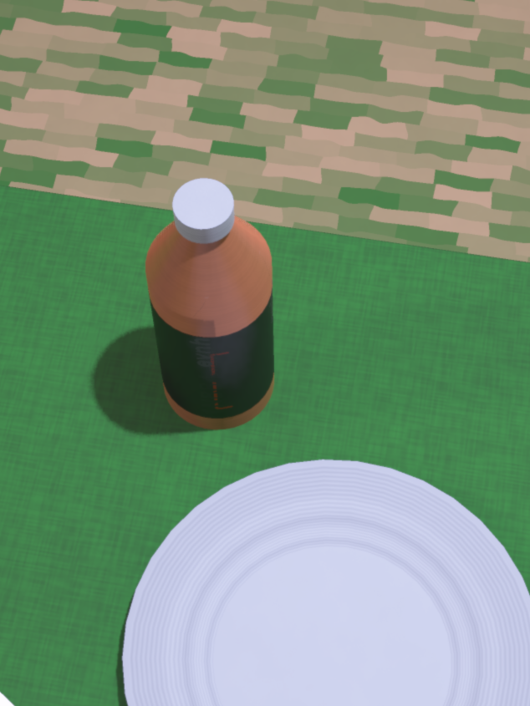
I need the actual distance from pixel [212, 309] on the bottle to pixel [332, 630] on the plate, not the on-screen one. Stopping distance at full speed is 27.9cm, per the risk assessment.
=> 19.2cm
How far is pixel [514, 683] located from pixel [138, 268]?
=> 34.1cm
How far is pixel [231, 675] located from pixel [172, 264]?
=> 22.5cm
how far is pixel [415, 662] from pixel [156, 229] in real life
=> 31.9cm
